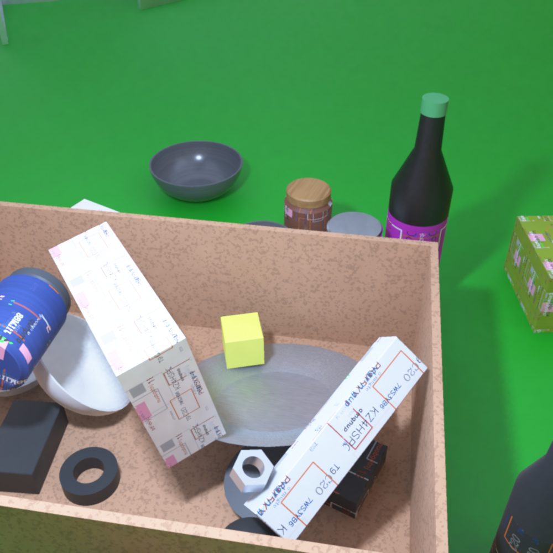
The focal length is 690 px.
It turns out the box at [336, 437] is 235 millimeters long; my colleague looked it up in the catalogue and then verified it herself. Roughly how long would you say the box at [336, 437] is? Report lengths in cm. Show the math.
Physical size ≈ 23.5 cm, as given
Answer: 23.5 cm
